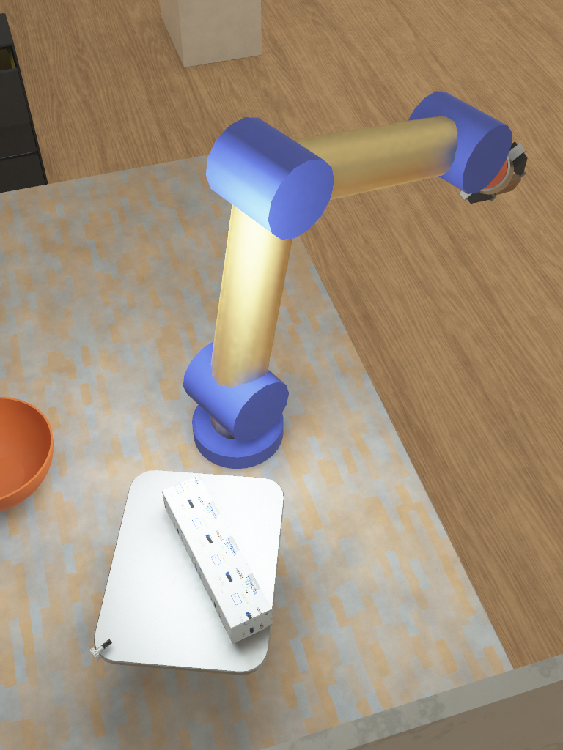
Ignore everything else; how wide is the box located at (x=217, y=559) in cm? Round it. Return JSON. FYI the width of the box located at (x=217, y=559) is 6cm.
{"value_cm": 6}
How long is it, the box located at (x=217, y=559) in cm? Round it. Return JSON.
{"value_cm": 22}
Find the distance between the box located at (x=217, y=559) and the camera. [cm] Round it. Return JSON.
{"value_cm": 113}
